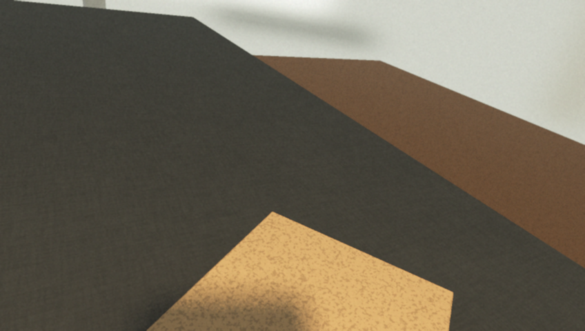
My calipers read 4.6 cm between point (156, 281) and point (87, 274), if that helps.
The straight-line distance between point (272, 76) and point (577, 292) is 60.7 cm.
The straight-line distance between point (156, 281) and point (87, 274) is 4.6 cm.
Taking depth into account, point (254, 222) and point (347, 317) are 14.8 cm apart.
